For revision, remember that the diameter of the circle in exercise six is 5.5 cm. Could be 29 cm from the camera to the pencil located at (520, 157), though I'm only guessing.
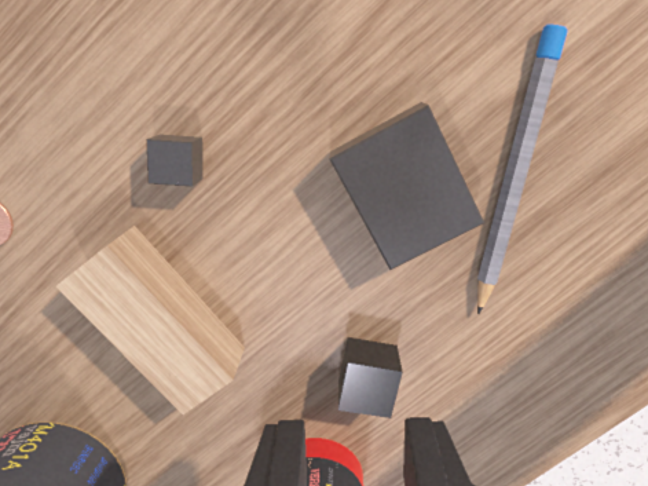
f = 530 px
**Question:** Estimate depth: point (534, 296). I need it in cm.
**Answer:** 25.4 cm

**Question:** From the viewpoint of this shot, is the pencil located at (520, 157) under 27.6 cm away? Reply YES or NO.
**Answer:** YES

